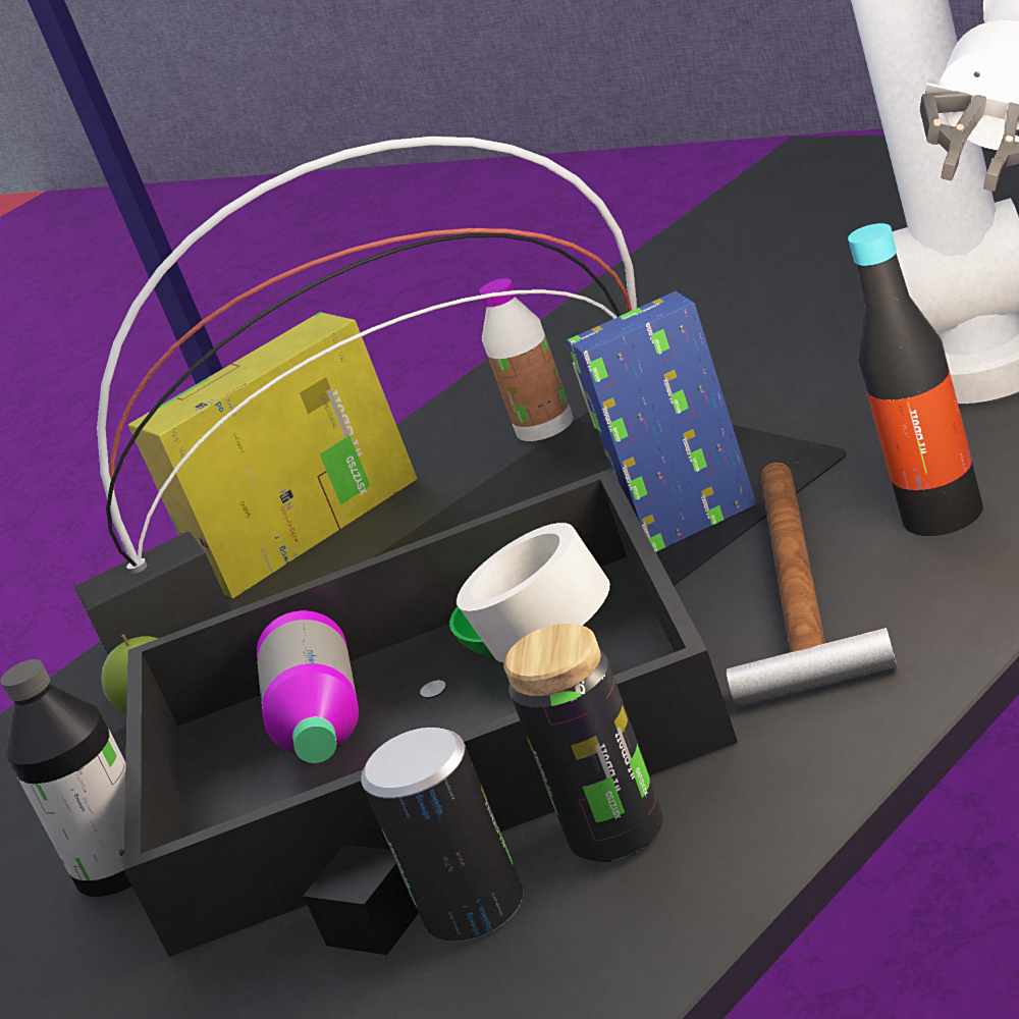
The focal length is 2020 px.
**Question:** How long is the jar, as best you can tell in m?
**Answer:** 0.15

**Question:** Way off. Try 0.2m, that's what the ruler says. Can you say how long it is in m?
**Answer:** 0.2

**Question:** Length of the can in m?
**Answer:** 0.17

